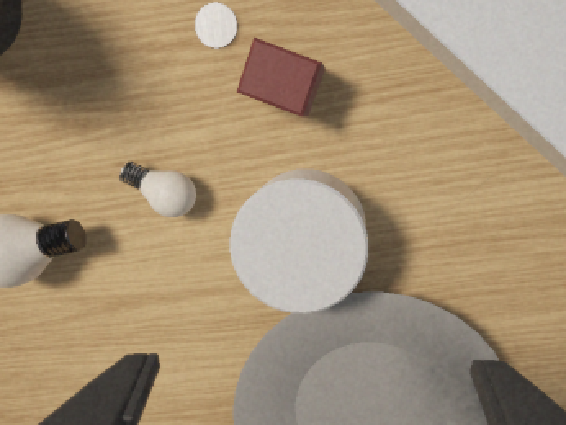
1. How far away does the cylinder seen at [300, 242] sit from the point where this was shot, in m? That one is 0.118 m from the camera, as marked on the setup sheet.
0.118
